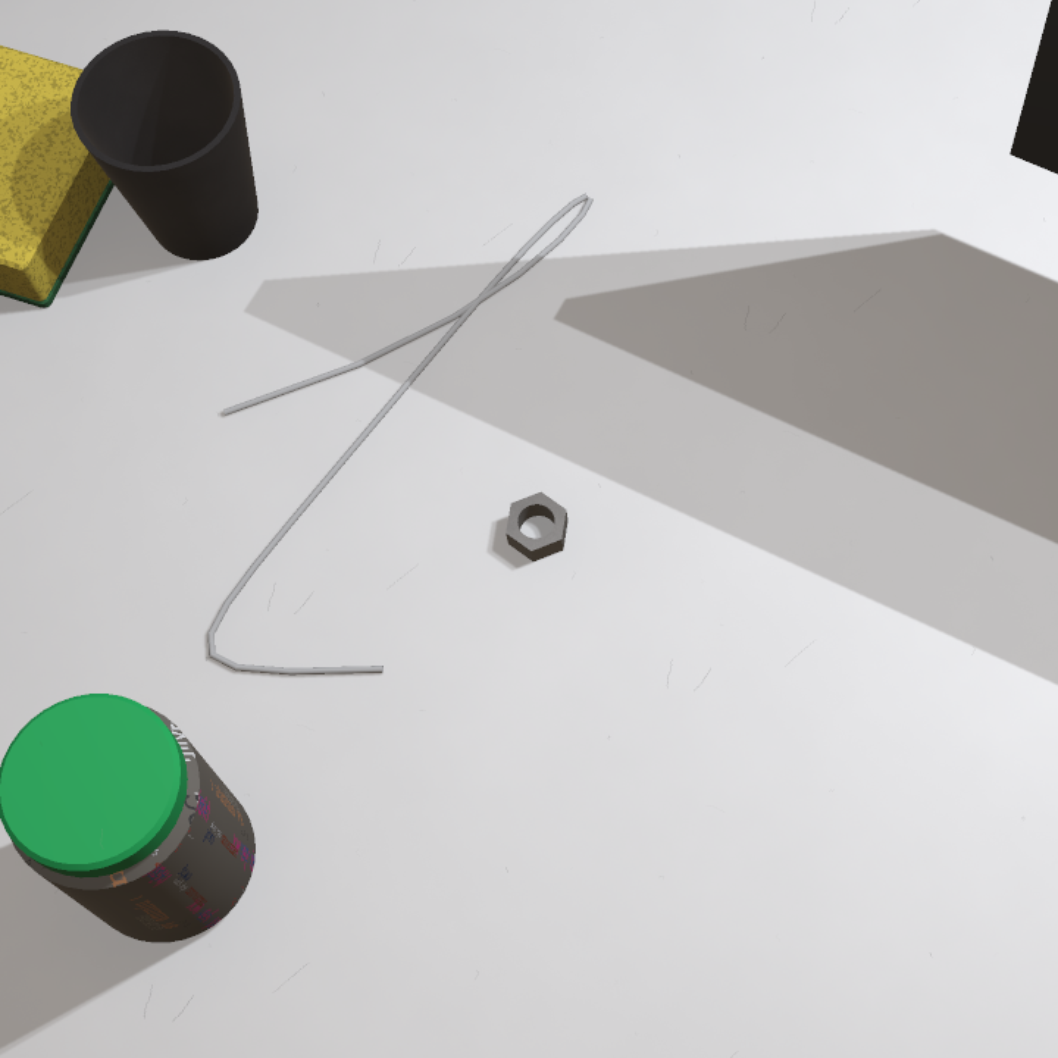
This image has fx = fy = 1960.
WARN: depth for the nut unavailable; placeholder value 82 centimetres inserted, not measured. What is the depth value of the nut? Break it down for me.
Real span: about 2.6 cm
Endpoints: (507, 521), (564, 531)
Span in the image = sqrt((564 - 507)^2 + (531 - 521)^2) = 58 px
Distance = focal length * real span / span in the image = 1960 * 2.6 / 58 = 87.9 cm
